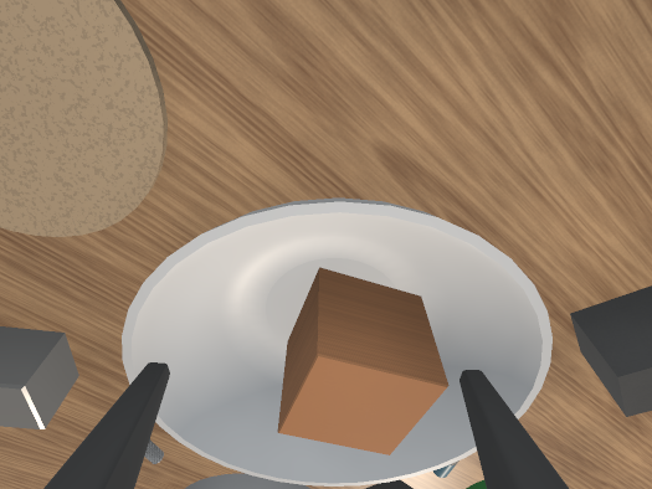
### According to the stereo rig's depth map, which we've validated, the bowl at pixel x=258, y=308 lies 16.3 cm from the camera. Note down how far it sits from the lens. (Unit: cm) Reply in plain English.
Depth: 16.3 cm.

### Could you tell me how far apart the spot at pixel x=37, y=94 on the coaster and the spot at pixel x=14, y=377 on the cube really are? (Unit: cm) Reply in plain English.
11.3 cm

